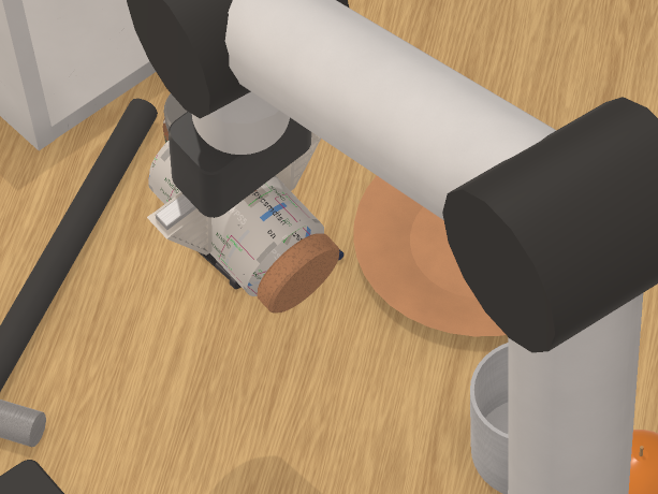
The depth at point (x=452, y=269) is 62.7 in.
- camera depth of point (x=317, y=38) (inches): 40.9
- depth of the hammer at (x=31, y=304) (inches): 61.9
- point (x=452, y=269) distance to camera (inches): 62.7
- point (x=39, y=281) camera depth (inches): 62.3
